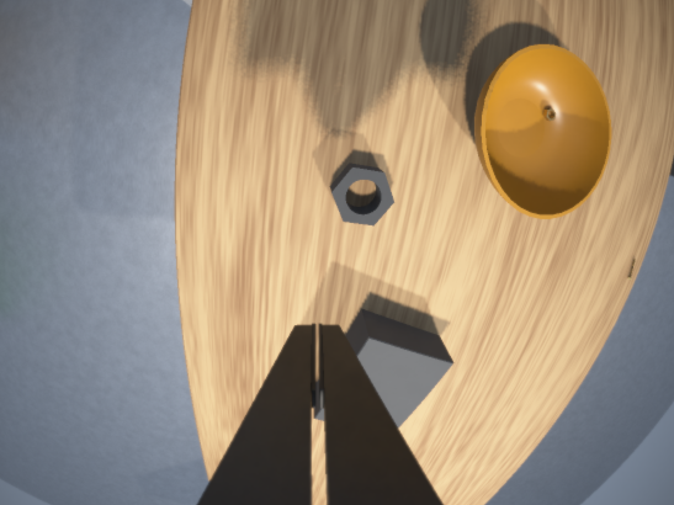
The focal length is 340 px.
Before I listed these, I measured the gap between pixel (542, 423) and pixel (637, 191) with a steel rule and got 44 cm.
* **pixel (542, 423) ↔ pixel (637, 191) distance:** 44 cm
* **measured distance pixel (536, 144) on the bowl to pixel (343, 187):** 21 cm
